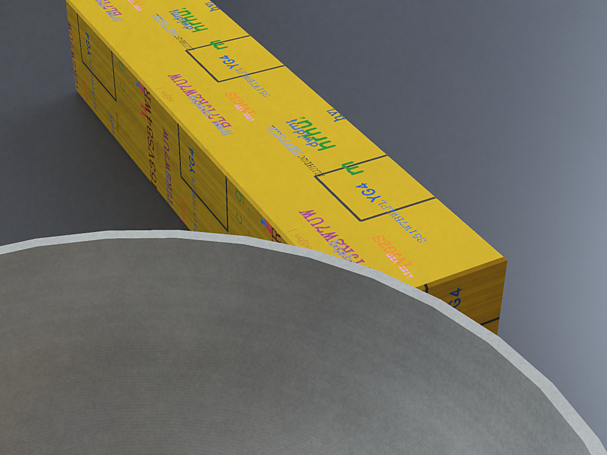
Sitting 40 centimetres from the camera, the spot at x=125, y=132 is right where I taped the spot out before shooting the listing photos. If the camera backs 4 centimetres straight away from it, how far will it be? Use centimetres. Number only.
44
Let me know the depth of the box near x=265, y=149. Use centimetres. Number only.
33.8
